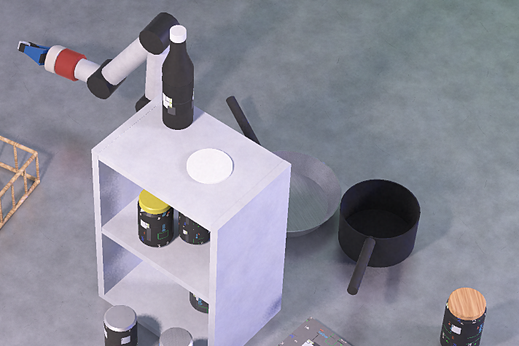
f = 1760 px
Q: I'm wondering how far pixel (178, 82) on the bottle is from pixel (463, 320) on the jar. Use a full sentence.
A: Going straight from pixel (463, 320) on the jar to pixel (178, 82) on the bottle covers 0.75 meters.
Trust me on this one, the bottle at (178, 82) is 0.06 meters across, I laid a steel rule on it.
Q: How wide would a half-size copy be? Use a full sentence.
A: That comes to 0.03 meters.
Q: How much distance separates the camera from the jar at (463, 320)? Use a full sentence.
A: The distance from the camera to the jar at (463, 320) is 3.58 meters.
